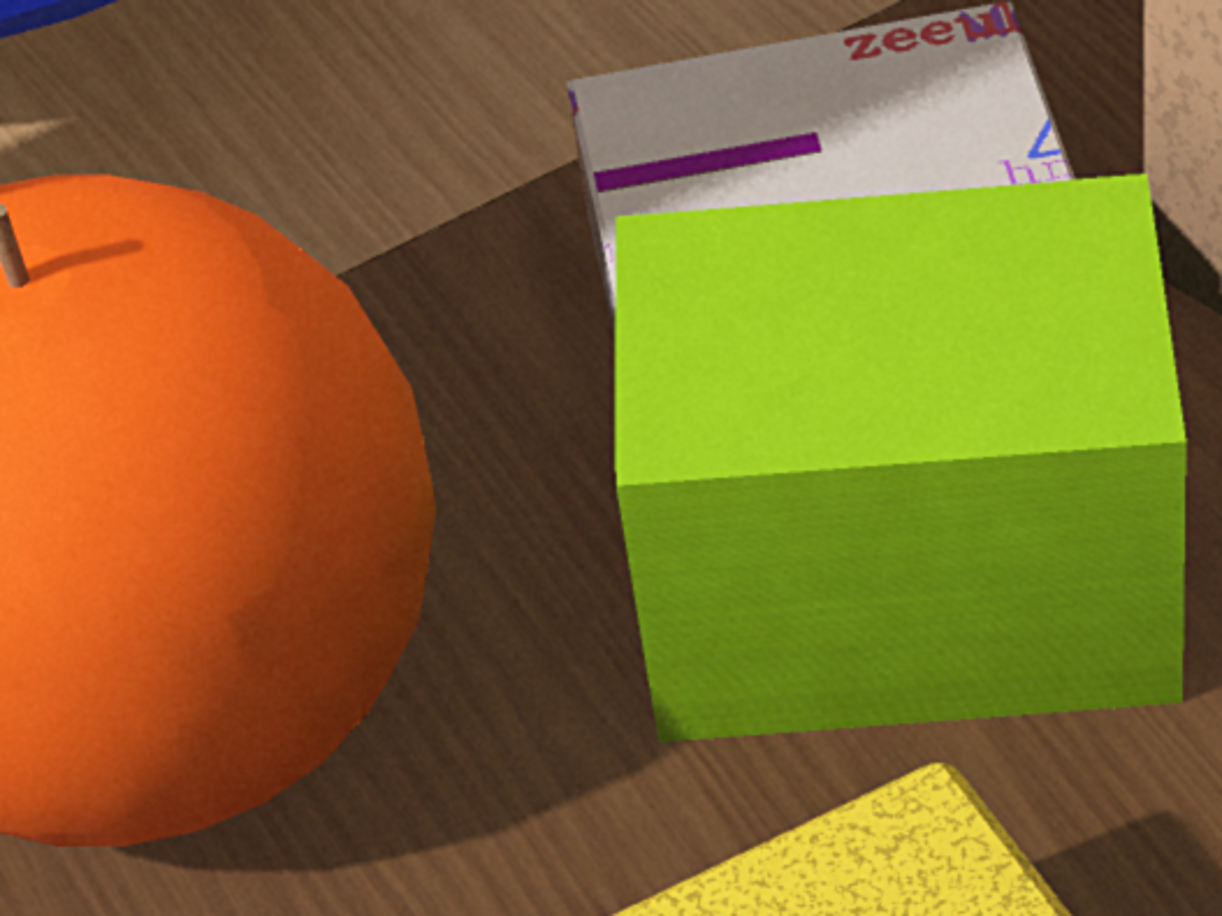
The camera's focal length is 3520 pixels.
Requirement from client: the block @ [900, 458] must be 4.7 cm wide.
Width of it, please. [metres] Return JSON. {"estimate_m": 0.065}
